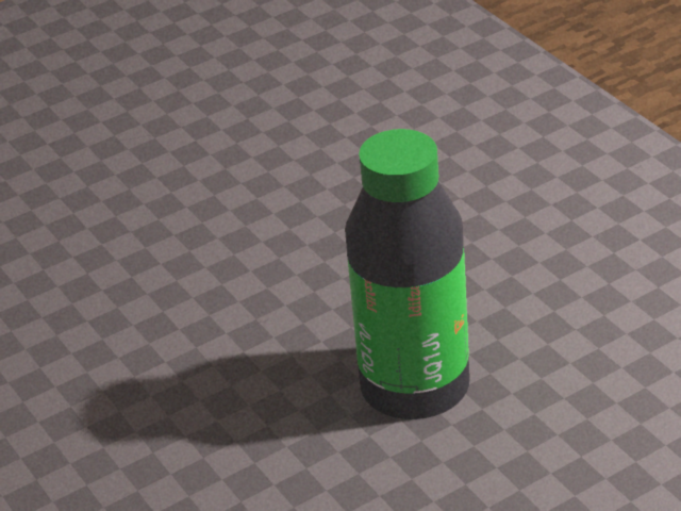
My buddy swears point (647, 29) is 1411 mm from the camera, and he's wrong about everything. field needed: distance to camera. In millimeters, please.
~2674 mm
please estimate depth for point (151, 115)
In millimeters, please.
~947 mm
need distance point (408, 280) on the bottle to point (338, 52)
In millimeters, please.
~296 mm
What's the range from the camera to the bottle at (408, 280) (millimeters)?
~710 mm
